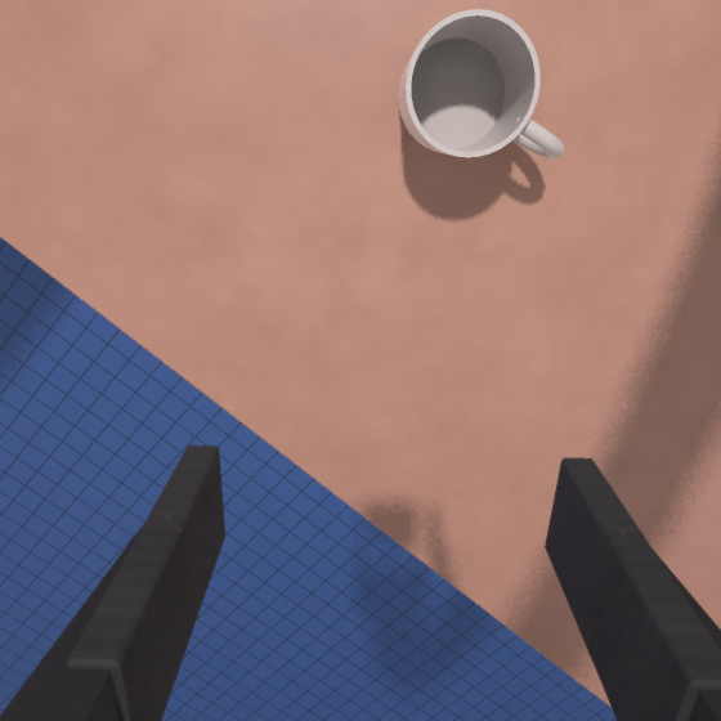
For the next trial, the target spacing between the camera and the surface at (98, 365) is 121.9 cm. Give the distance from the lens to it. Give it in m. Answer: The depth is 1.156 m.
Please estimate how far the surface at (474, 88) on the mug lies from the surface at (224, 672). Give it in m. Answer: It's about 1.513 m.
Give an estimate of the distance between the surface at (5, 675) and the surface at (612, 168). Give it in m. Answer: ~1.792 m
